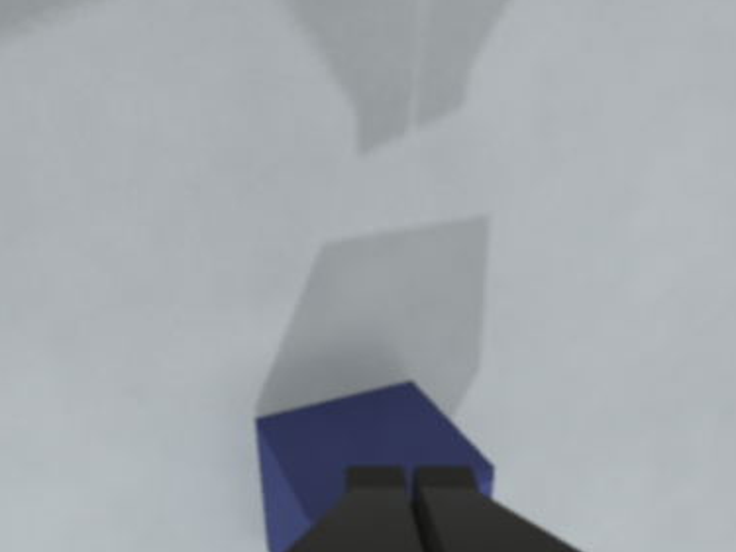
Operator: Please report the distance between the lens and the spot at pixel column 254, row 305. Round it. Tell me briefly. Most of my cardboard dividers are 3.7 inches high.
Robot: Somewhere near 5 inches.
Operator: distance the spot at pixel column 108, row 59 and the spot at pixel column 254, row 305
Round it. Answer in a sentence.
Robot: I get 2 inches.
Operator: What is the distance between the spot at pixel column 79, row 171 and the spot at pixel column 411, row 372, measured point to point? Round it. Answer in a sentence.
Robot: My estimate is 3 inches.
